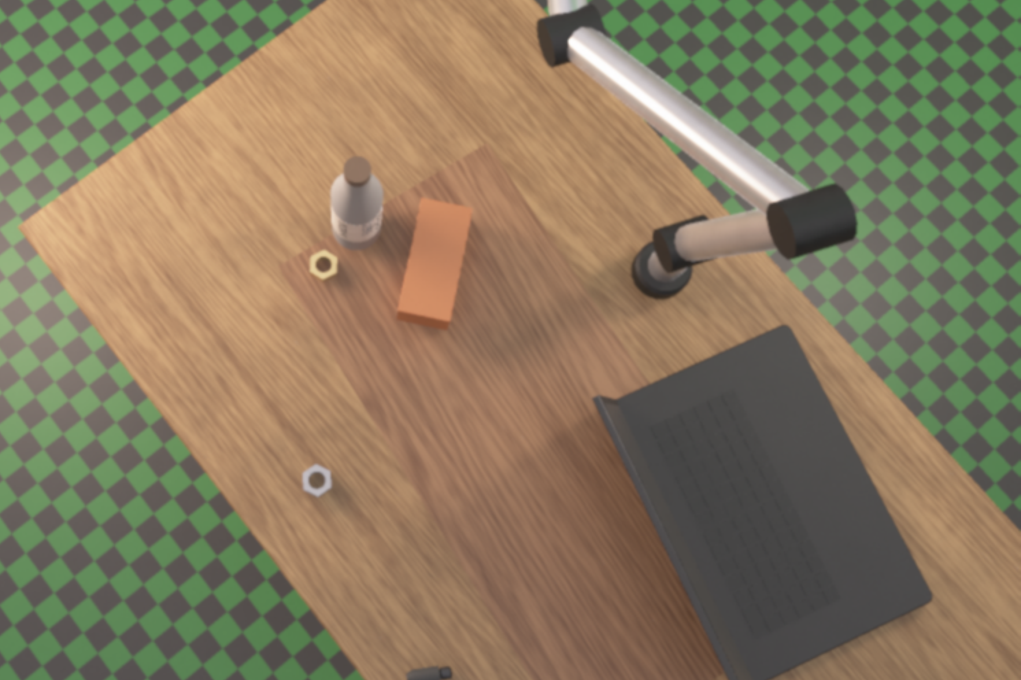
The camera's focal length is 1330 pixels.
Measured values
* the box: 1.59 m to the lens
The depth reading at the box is 1.59 m.
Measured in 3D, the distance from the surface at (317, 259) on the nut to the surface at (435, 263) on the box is 0.15 m.
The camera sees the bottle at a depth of 1.49 m.
